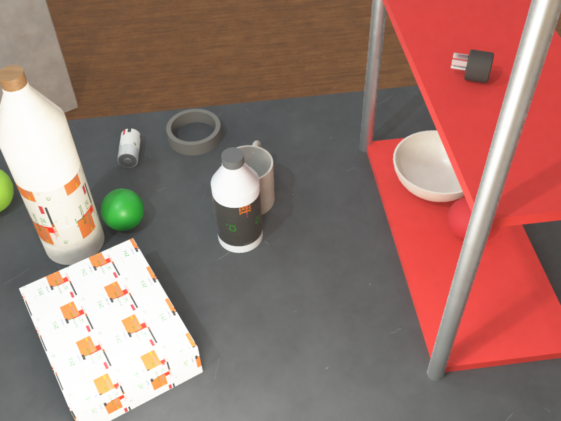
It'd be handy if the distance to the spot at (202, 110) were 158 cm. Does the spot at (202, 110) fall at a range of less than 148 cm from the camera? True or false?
true
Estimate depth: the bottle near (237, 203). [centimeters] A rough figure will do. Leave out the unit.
93
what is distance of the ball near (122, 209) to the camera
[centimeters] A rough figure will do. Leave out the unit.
100
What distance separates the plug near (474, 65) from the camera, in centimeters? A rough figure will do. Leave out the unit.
77
